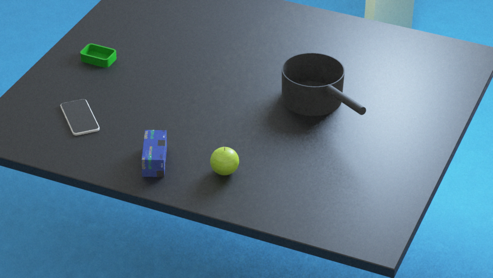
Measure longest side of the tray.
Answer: 0.1 meters
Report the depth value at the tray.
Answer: 3.67 meters
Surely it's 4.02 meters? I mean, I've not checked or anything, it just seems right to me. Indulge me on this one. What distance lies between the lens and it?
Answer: 3.67 meters
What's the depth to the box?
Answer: 3.21 meters
